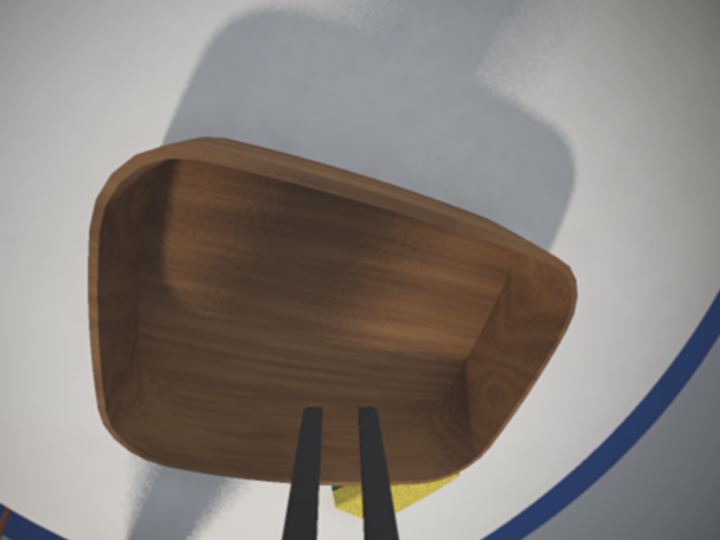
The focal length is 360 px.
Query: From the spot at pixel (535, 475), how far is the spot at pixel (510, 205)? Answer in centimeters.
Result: around 36.9 cm
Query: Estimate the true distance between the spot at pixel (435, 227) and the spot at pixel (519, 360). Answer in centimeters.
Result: around 9.1 cm
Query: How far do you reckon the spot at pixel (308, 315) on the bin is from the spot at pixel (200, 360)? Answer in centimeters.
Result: around 7.1 cm
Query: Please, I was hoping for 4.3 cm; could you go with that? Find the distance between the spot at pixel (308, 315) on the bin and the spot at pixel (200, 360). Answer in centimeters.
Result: around 7.1 cm
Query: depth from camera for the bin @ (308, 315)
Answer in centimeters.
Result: around 19.4 cm
